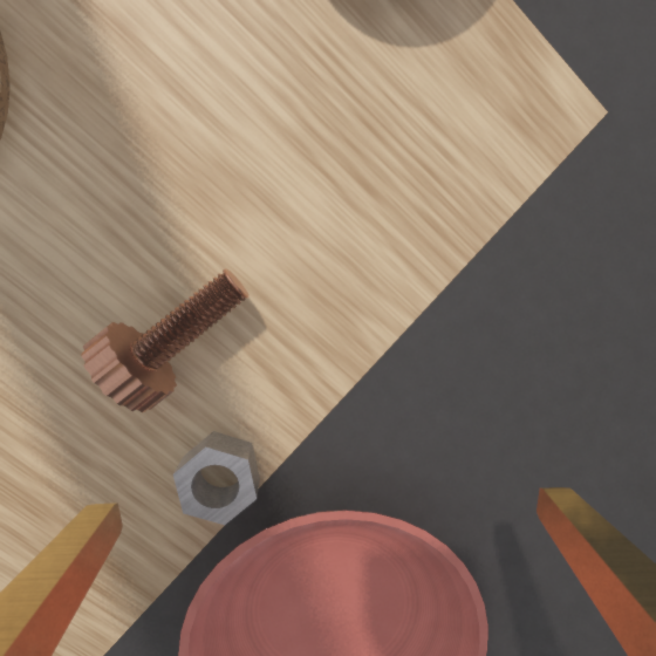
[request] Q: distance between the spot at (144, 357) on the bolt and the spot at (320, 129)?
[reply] 9.3 cm
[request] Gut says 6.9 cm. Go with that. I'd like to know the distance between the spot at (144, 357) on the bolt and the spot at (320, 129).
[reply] 9.3 cm
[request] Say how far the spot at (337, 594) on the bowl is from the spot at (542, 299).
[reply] 13.9 cm
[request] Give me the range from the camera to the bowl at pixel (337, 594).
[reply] 16.4 cm
